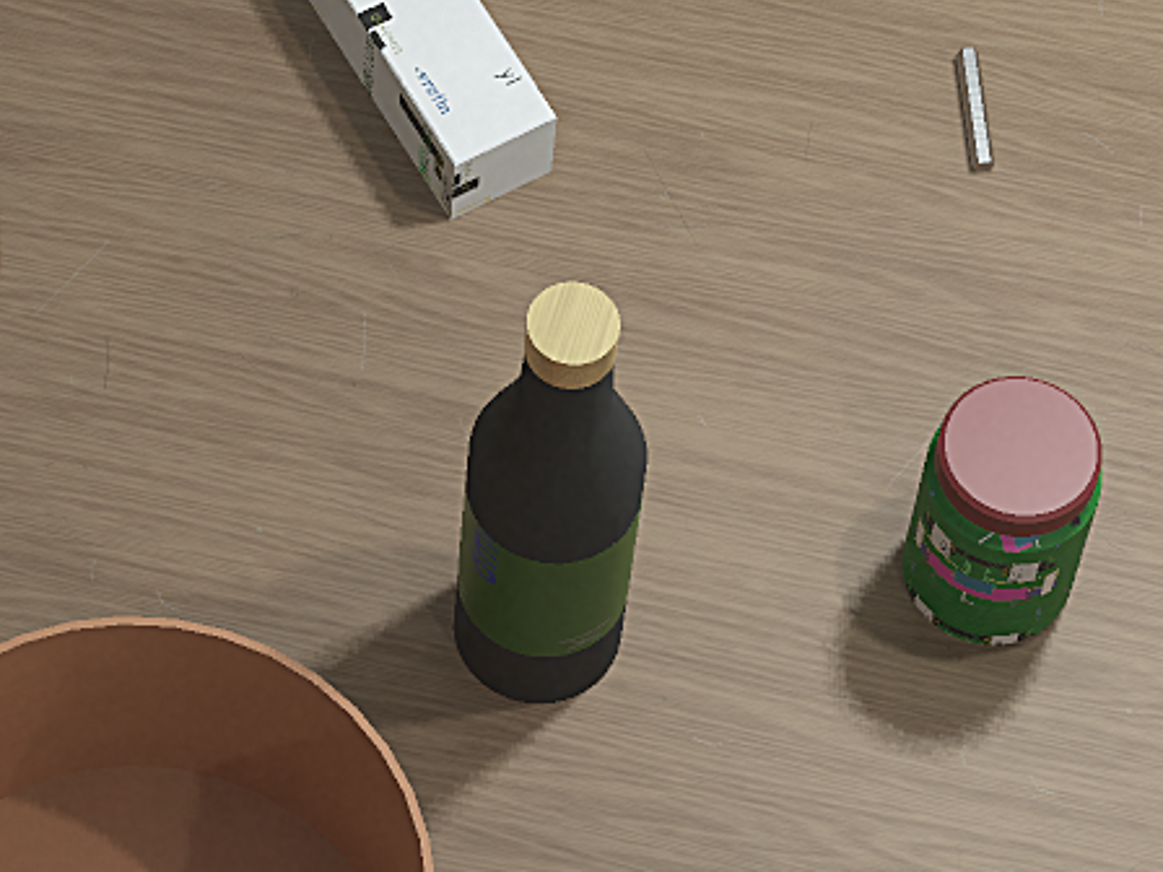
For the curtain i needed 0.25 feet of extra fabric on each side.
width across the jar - 0.2 feet
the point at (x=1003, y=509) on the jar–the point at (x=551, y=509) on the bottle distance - 0.5 feet
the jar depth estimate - 6.4 feet
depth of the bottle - 6.2 feet
